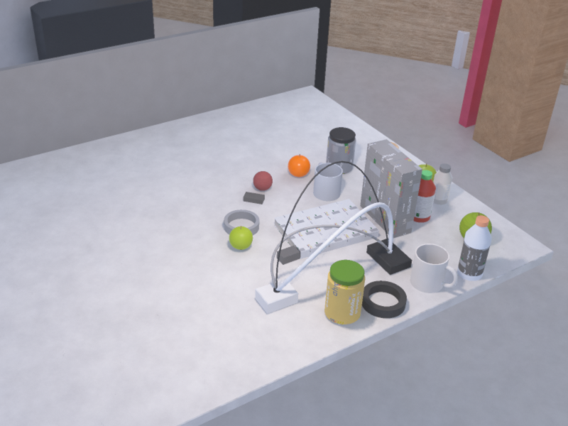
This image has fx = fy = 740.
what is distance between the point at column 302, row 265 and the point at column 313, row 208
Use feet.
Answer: 1.2 feet.
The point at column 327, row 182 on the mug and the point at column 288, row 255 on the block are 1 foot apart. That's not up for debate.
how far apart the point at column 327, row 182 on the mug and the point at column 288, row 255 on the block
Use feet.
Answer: 1 foot.
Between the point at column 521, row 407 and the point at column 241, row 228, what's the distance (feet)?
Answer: 3.9 feet.
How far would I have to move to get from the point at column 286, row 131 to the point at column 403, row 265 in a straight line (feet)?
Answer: 2.5 feet.
